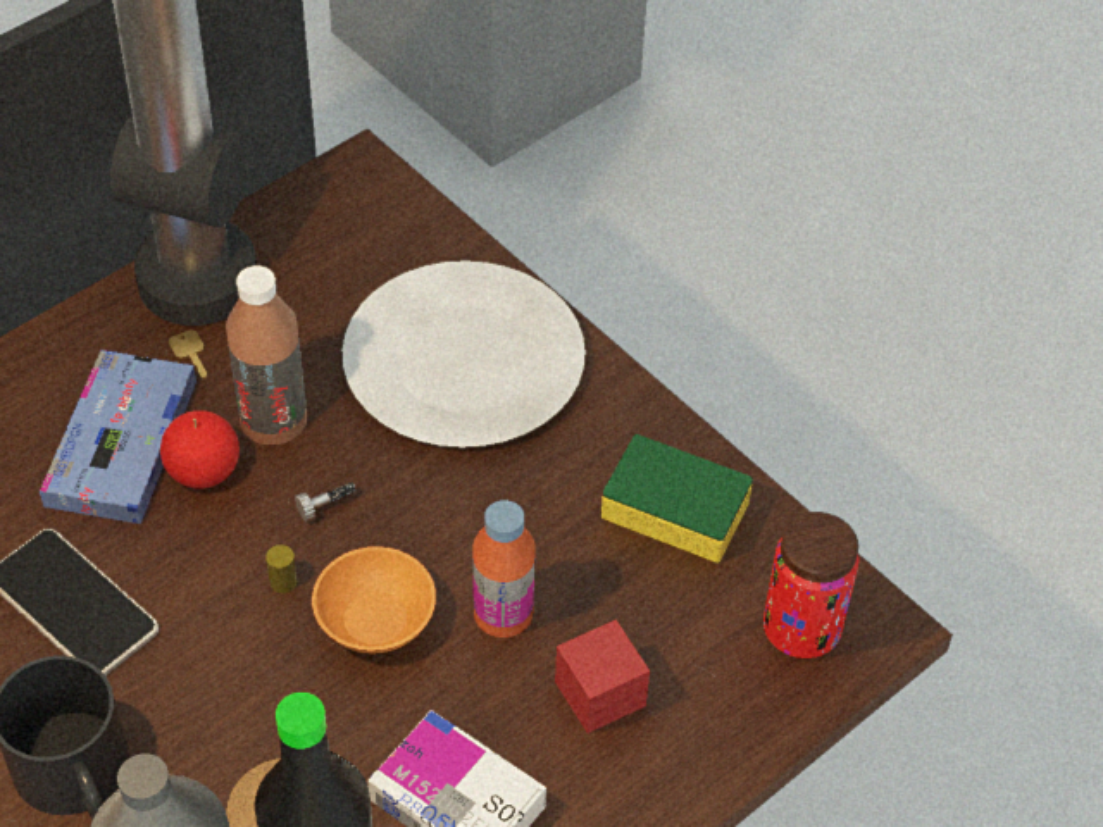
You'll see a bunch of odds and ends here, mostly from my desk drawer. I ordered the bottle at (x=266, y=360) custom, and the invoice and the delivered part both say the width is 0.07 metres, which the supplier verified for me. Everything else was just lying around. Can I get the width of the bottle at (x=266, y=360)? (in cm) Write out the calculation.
True size ≈ 7.0 cm, as given
No estimate is needed, so the answer is 7.0 cm.
